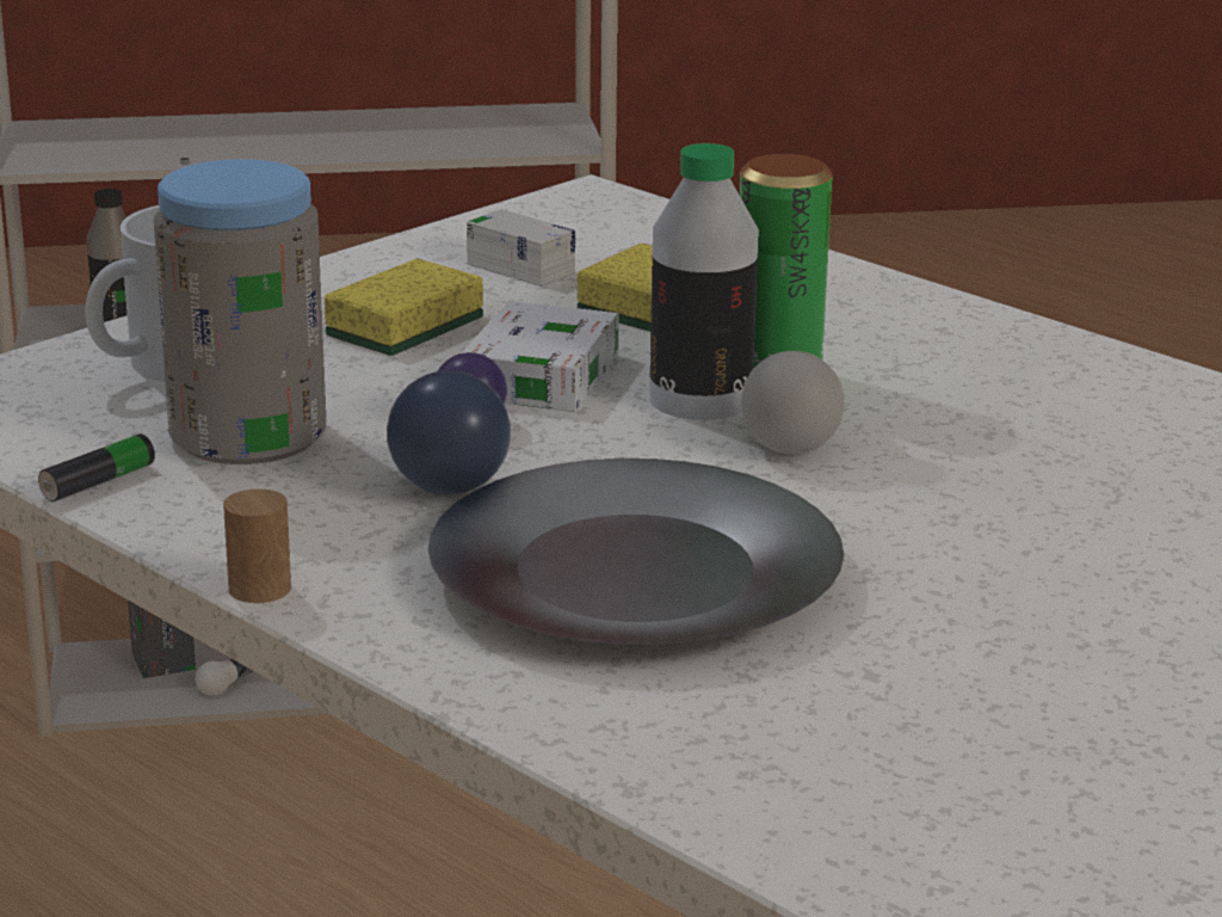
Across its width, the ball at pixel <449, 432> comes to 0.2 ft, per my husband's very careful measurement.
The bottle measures 0.2 ft across.
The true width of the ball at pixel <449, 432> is 0.2 ft.
